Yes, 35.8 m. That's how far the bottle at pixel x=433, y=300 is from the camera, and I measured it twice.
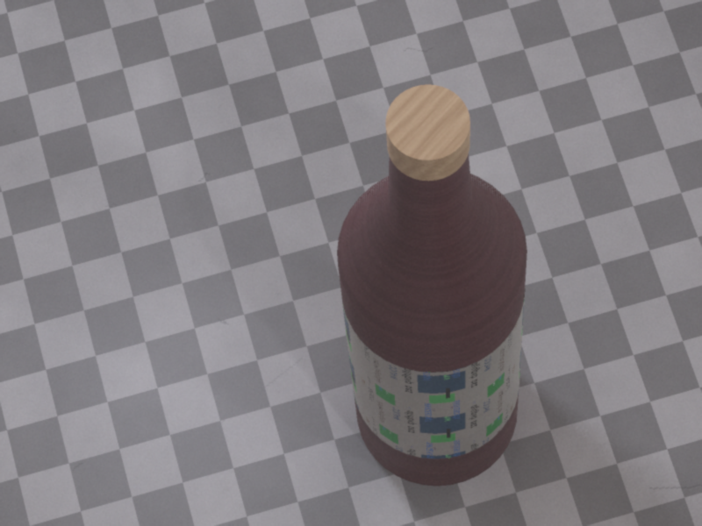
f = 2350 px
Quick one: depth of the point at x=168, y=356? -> It's 44.4 inches away.
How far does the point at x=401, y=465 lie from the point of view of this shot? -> It's 42.6 inches away.
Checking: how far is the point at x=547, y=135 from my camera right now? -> Roughly 45.9 inches from the viewpoint.
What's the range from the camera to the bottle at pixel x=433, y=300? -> That 35.8 m doesn't fit this picture. I'd estimate 35.8 inches.
